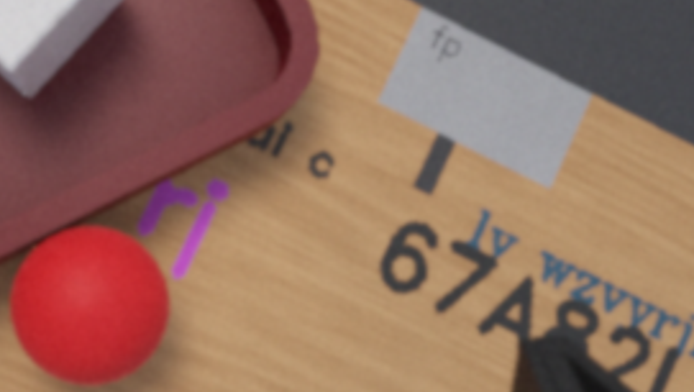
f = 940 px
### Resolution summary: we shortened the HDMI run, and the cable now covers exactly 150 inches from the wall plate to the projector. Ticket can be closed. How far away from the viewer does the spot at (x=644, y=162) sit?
11.4 inches

